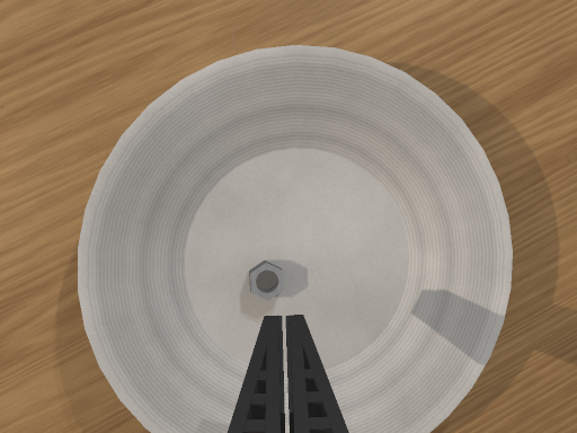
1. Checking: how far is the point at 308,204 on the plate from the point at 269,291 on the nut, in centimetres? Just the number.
3.7
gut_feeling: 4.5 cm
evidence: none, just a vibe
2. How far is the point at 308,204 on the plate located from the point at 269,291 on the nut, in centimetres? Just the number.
3.7
